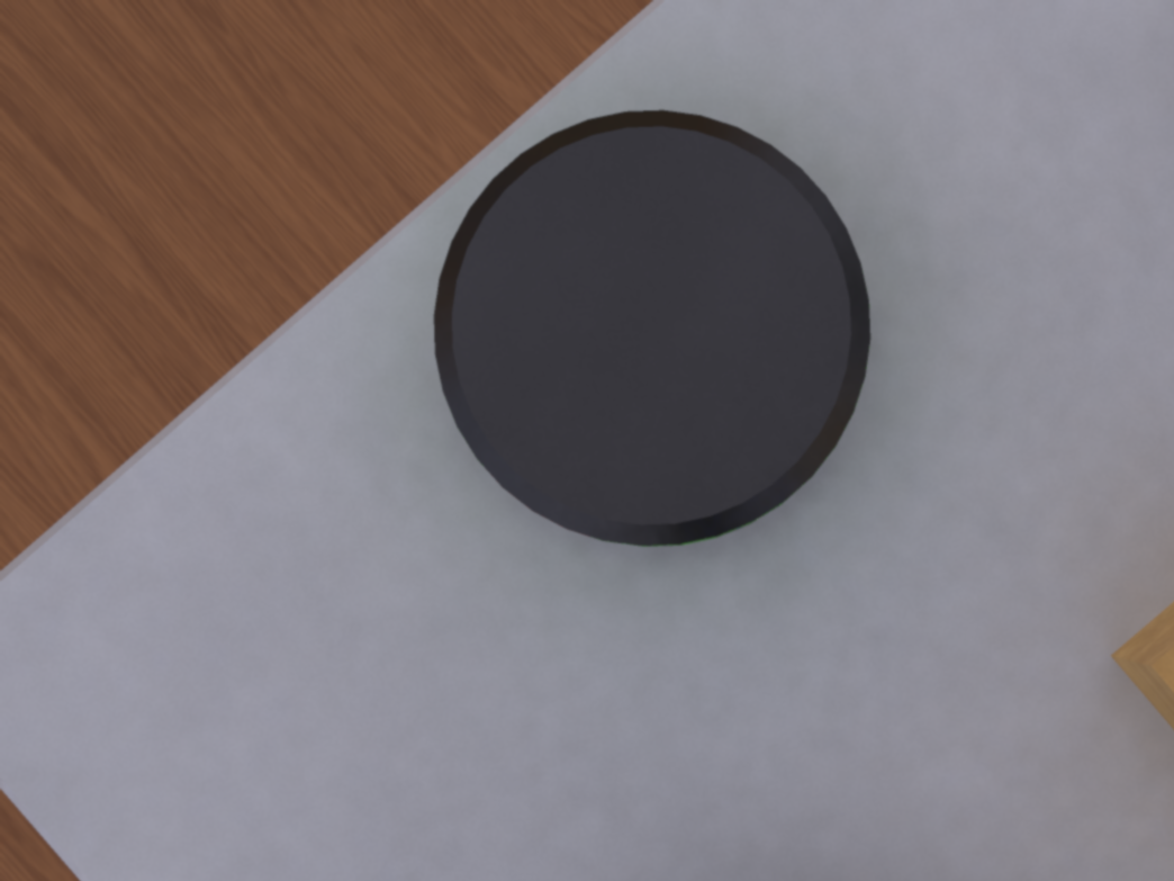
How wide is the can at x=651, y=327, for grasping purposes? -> around 84 millimetres
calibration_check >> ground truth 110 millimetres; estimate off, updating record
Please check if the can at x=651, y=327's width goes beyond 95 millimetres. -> yes
